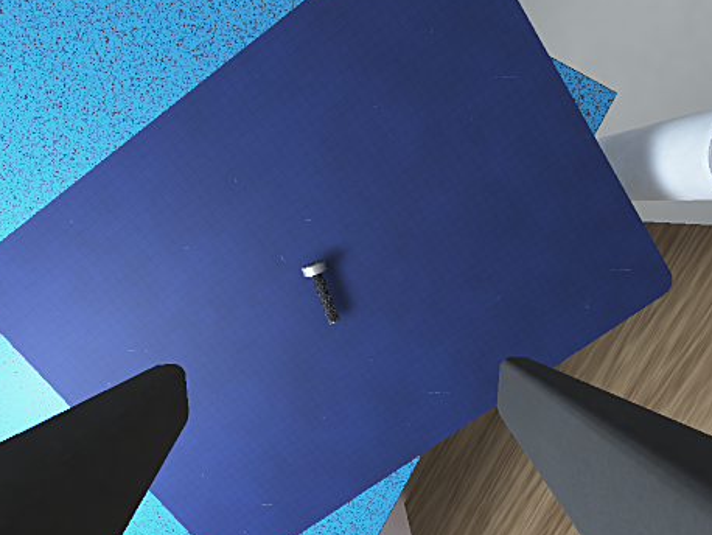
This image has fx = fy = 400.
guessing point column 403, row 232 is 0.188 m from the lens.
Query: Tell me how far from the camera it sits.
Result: Approximately 0.387 m.
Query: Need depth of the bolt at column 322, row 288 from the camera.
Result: Approximately 0.376 m.
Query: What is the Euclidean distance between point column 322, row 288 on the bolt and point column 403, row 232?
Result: Approximately 0.095 m.
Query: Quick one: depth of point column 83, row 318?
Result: Approximately 0.384 m.
